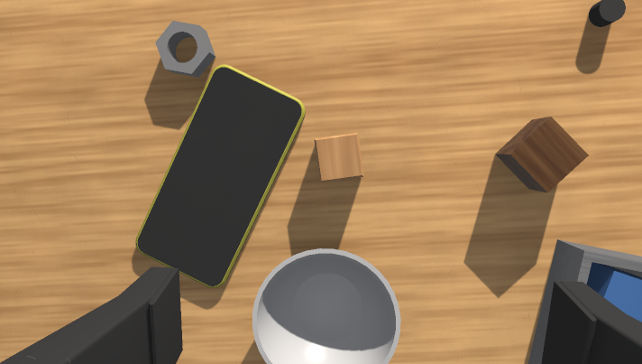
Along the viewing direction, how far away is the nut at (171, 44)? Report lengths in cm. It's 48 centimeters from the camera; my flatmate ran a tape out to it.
48 centimeters.
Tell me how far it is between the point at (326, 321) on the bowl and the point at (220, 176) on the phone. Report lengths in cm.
17.3 centimeters.
